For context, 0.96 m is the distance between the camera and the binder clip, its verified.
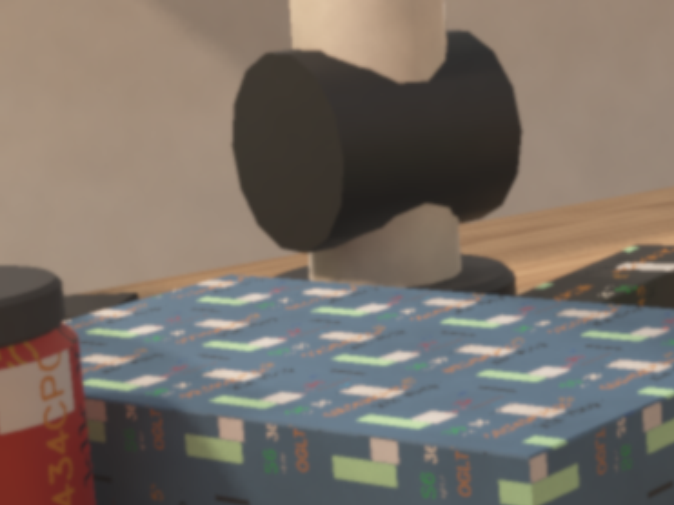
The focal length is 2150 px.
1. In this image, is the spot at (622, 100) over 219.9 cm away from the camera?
No.
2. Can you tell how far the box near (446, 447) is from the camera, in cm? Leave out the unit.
61.9
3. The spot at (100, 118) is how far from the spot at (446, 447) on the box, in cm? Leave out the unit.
83.9
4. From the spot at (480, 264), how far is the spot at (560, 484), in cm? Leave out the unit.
41.4
